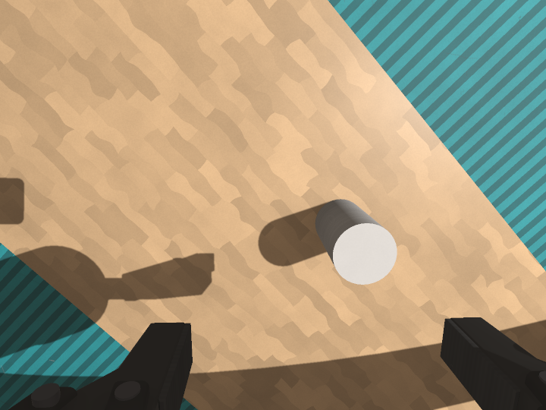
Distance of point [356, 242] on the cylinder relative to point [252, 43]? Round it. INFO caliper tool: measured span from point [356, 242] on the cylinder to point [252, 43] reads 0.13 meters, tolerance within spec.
0.13 meters
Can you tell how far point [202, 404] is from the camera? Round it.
0.26 meters
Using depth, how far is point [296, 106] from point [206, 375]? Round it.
0.2 meters
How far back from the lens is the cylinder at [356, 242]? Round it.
0.18 meters
